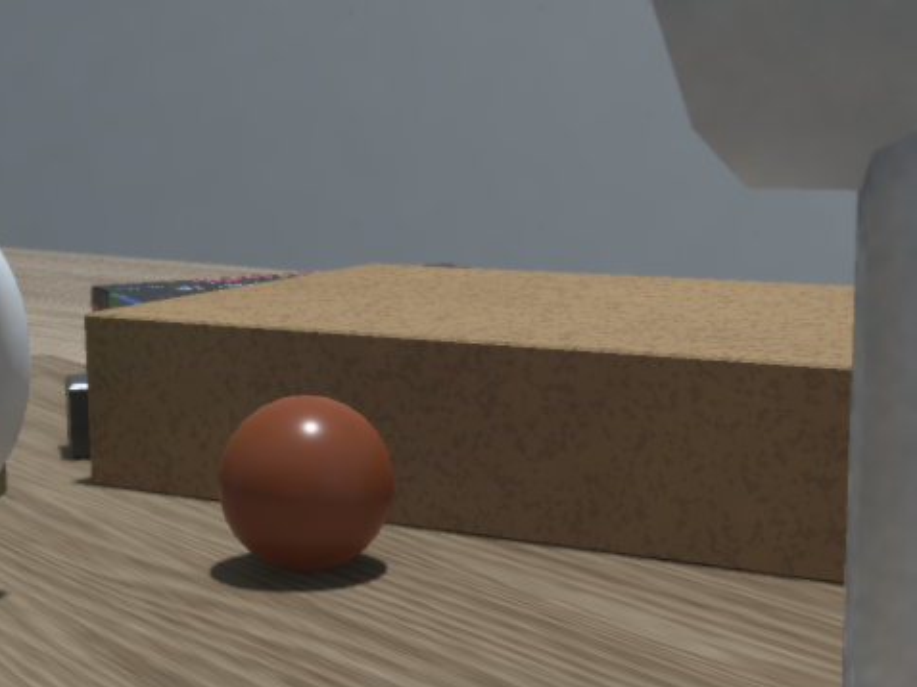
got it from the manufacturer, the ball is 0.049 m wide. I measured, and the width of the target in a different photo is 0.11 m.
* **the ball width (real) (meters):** 0.049
